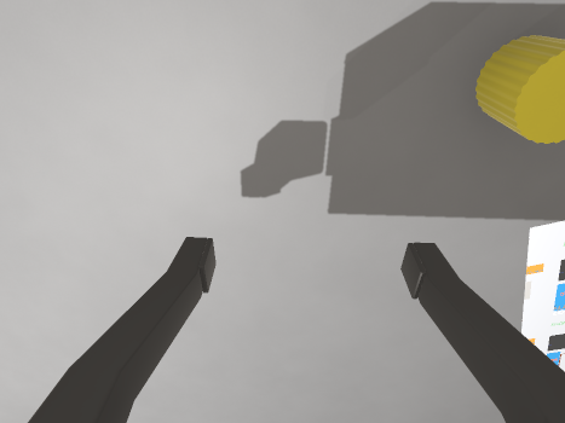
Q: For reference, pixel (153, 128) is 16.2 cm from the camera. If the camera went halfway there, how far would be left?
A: 8.1 cm.
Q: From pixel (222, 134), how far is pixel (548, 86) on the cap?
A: 12.8 cm.
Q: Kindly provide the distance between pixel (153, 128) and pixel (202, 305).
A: 12.2 cm.
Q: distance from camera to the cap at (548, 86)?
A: 11.7 cm.
